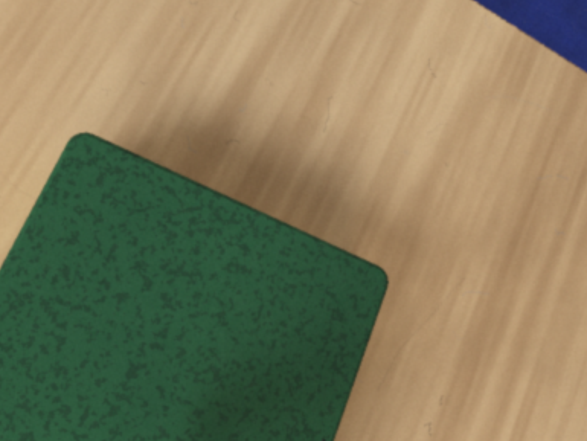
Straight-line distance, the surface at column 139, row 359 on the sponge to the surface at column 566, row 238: 5.1 inches.
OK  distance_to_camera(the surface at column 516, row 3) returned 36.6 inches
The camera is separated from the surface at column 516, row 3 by 36.6 inches.
